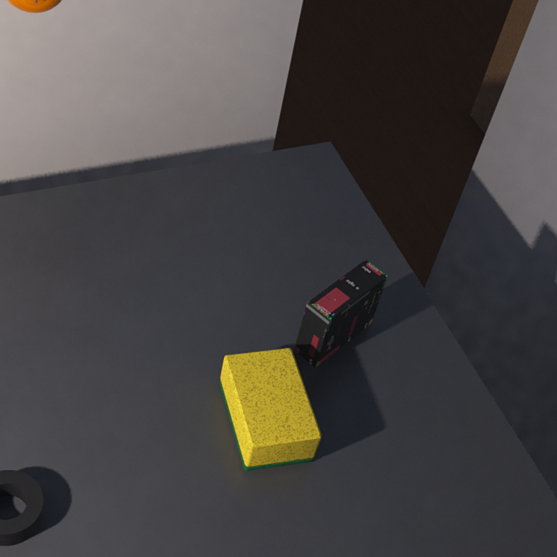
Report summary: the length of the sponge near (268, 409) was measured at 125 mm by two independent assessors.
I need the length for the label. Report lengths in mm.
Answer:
The stated value is 125 mm.
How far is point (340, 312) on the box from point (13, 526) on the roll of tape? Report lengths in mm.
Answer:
409 mm
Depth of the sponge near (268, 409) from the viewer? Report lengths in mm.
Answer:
That's 1082 mm.
